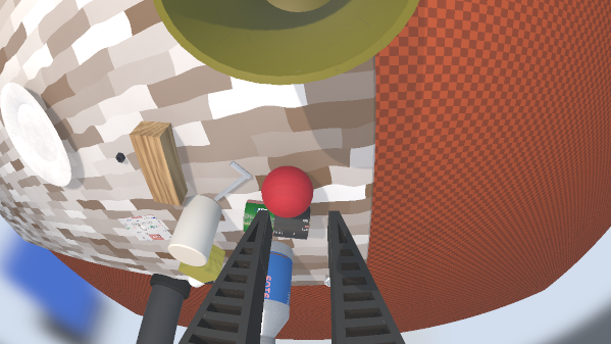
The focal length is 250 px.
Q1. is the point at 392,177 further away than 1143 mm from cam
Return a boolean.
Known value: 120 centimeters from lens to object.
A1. True

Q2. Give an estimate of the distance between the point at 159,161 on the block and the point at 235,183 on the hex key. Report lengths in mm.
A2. 81 mm.

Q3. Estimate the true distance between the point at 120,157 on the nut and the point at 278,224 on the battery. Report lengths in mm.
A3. 198 mm.

